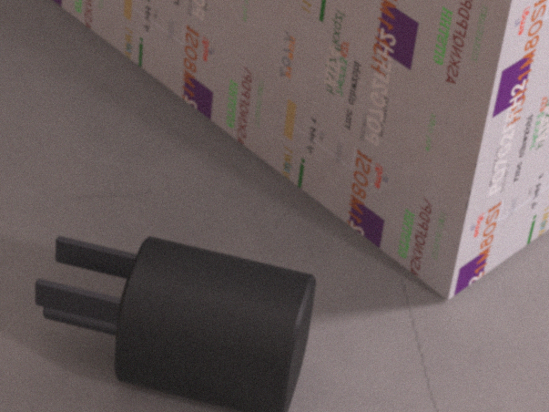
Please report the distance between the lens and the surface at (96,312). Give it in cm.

38.2

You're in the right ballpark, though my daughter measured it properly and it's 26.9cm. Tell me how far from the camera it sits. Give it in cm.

26.9

